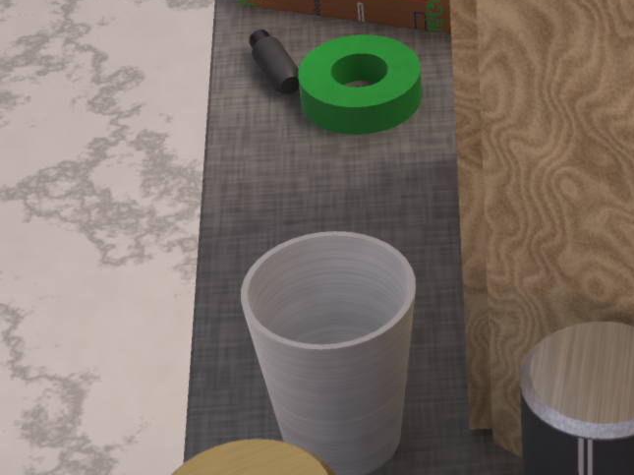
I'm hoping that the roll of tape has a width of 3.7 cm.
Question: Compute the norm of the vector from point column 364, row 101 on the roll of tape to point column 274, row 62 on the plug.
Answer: 6.7 cm

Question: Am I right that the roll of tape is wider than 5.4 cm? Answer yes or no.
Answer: yes

